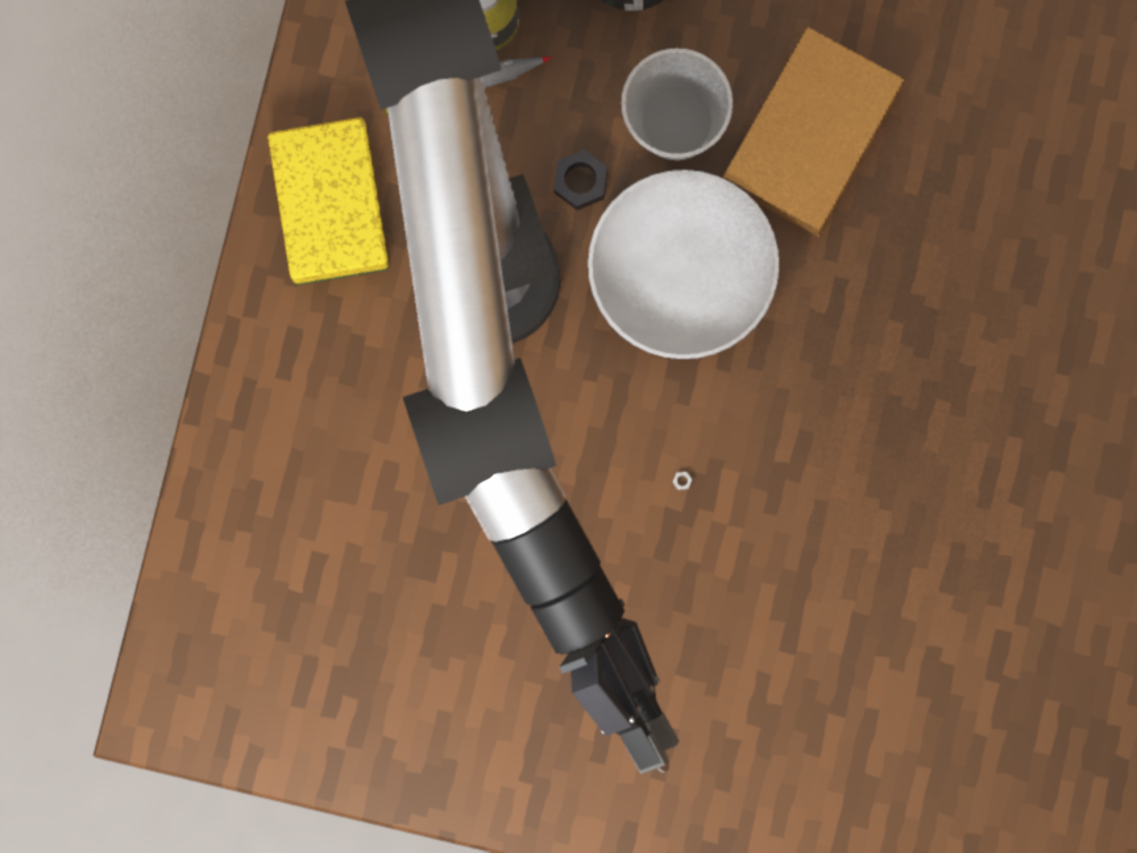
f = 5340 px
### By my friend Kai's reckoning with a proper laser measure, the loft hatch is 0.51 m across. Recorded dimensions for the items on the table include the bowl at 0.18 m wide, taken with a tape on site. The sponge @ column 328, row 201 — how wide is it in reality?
0.09 m

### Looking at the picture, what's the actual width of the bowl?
0.18 m

